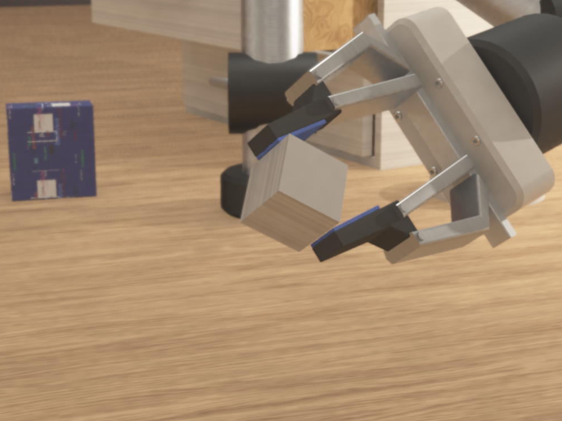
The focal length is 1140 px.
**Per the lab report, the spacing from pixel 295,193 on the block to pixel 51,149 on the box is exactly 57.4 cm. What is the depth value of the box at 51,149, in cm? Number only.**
100.9

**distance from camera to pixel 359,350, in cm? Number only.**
66.4

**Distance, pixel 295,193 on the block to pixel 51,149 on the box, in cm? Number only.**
57.4

